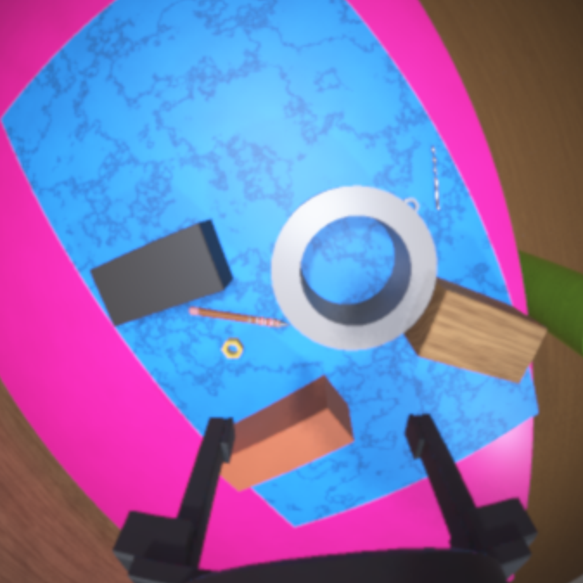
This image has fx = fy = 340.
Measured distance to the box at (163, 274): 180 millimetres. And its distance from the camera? 180 millimetres.
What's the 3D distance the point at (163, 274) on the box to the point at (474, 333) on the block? About 175 millimetres.
